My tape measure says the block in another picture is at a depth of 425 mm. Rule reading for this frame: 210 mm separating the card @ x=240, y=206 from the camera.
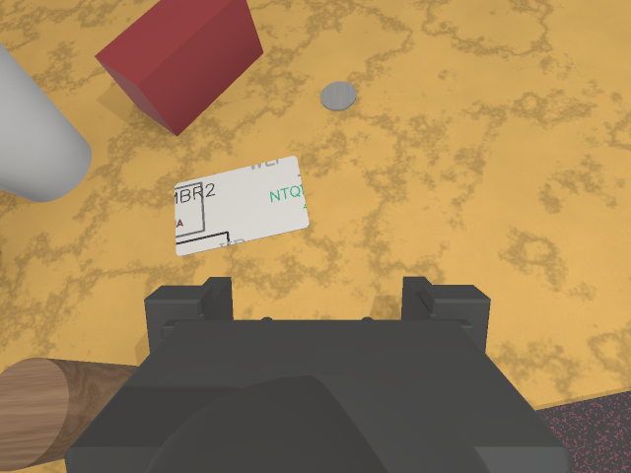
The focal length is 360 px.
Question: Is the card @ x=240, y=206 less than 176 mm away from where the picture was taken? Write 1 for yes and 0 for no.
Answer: 0

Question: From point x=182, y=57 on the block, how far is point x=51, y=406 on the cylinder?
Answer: 183 mm.

